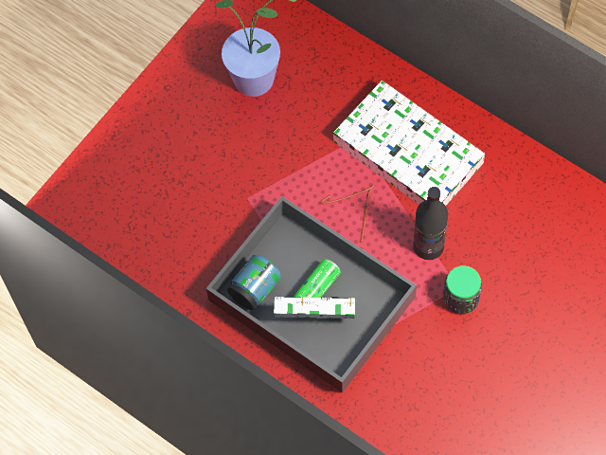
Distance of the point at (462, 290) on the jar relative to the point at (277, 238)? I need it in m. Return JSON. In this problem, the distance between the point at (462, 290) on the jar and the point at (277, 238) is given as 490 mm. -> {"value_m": 0.49}
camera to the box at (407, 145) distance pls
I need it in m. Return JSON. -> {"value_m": 4.12}
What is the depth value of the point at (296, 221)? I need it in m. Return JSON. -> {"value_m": 4.1}
